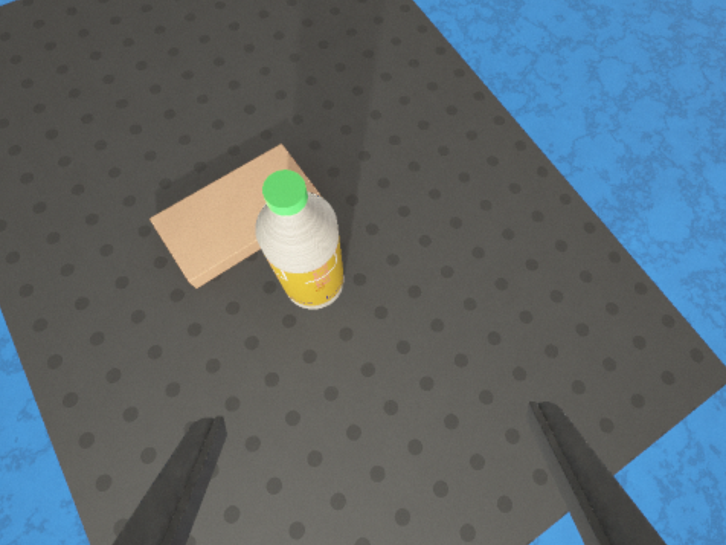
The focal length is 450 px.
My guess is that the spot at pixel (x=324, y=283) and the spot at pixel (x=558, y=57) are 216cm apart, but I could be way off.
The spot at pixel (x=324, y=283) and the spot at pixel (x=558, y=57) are 175cm apart.
